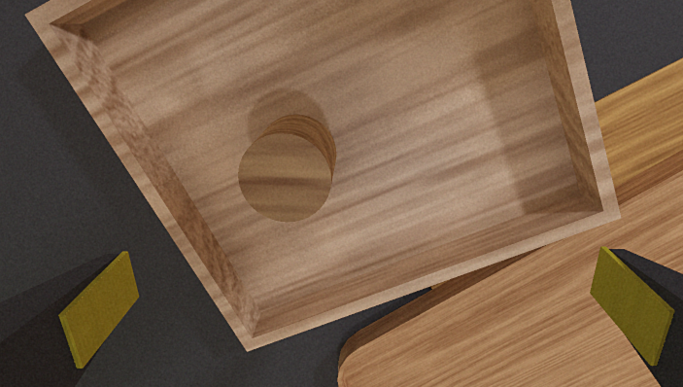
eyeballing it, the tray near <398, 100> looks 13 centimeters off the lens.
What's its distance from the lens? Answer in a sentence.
Along the camera's viewing axis, the tray near <398, 100> is 18.5 centimeters out.

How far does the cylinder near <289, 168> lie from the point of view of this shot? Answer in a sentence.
The scene depth at the cylinder near <289, 168> is 16 centimeters.

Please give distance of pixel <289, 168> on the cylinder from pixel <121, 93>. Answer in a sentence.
The vector from pixel <289, 168> on the cylinder to pixel <121, 93> has a length of 8.3 centimeters.

